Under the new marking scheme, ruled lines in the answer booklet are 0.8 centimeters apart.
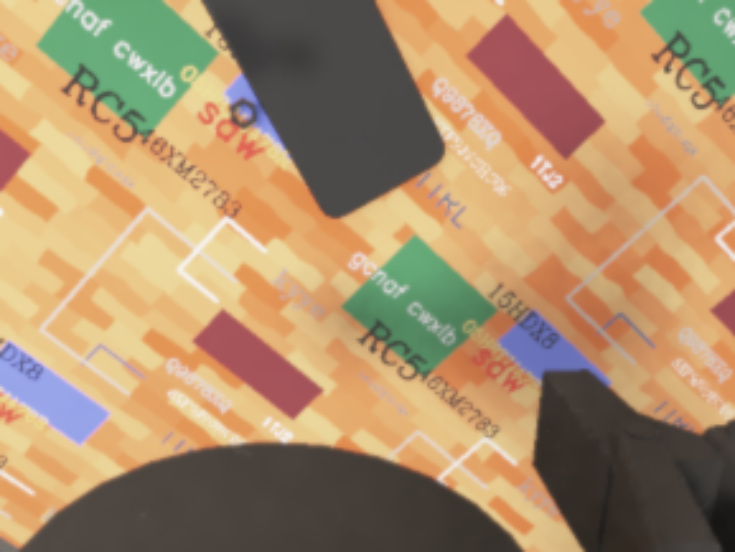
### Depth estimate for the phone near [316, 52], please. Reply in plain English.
The distance from the camera to the phone near [316, 52] is 38.5 centimeters.

